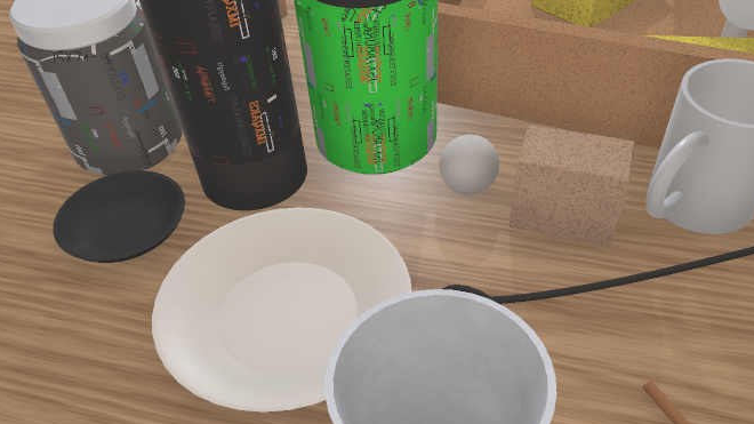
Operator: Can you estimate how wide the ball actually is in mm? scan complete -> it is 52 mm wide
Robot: 52 mm
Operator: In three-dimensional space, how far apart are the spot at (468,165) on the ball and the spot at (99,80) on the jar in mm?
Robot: Roughly 332 mm
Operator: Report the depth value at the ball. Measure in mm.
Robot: Roughly 605 mm
